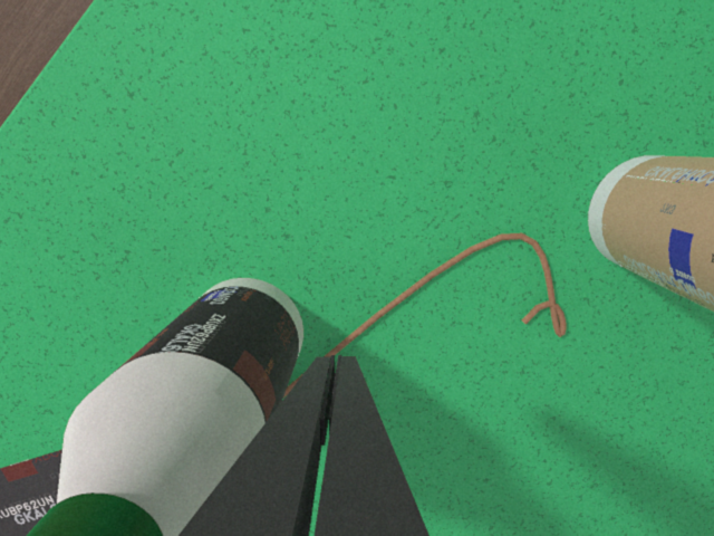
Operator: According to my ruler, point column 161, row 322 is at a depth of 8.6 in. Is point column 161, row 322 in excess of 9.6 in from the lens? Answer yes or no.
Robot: no
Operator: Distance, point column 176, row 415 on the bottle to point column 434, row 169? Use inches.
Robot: 5.3 in
